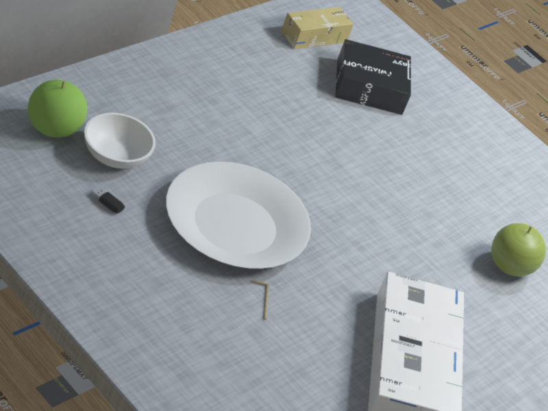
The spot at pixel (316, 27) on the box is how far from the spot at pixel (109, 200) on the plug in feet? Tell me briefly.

Looks like 1.5 ft.

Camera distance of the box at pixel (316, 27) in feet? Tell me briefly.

6.9 ft, roughly.

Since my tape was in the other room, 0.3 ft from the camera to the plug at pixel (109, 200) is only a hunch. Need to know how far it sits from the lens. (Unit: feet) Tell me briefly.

Depth: 5.8 ft.

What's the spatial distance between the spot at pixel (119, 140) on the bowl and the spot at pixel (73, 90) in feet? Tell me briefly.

About 0.3 ft, straight-line.

